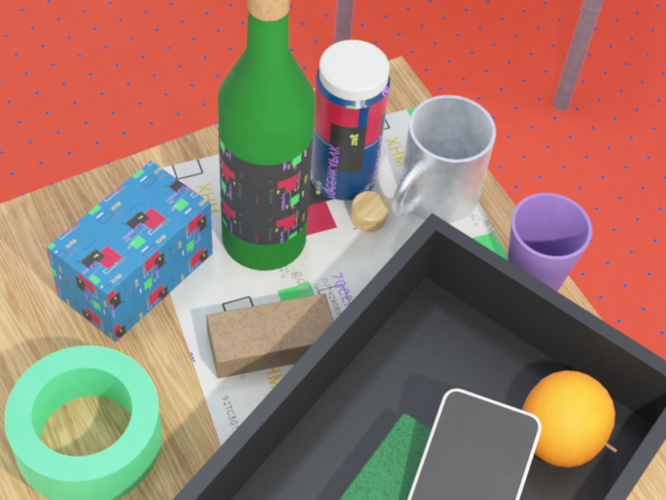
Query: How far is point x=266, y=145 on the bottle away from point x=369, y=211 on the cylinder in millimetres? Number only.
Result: 187
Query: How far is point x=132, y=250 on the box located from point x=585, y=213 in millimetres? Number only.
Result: 379
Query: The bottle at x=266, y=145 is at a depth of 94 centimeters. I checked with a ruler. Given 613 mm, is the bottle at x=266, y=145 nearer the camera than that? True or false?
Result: false
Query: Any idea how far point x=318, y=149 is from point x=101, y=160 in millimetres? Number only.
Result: 911
